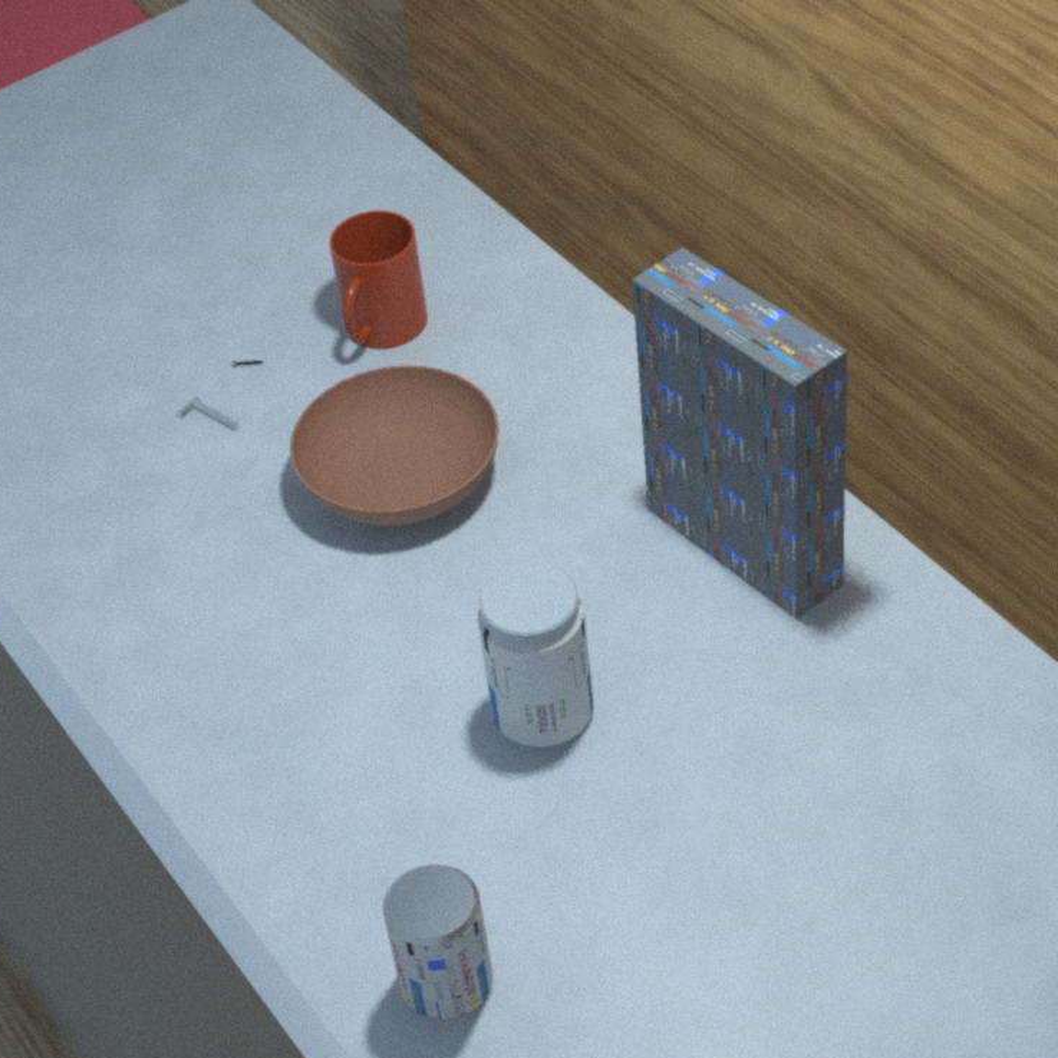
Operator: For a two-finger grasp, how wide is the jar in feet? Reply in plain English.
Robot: The jar has a width of 0.3 feet.
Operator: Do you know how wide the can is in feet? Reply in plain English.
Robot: The span of the can from edge to edge is 0.2 feet.
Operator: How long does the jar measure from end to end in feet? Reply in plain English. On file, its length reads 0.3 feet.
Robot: Along its longest axis, the jar measures 0.3 feet.
